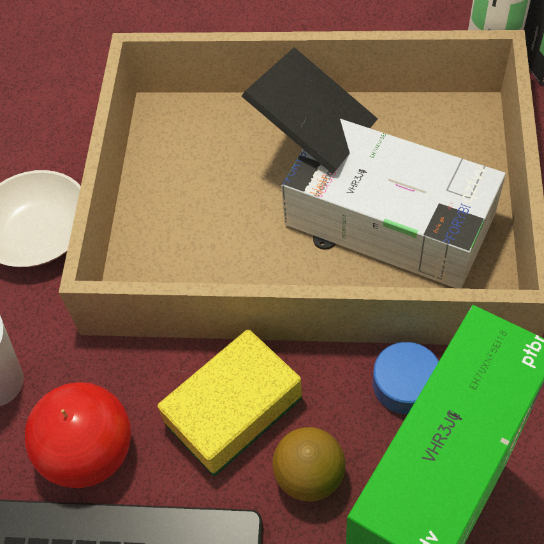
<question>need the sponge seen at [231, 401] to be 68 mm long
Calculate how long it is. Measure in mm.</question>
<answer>104 millimetres</answer>
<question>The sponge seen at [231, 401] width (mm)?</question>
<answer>73 millimetres</answer>
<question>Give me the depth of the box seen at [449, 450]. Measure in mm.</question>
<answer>514 millimetres</answer>
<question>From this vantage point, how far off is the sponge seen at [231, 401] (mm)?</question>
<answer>723 millimetres</answer>
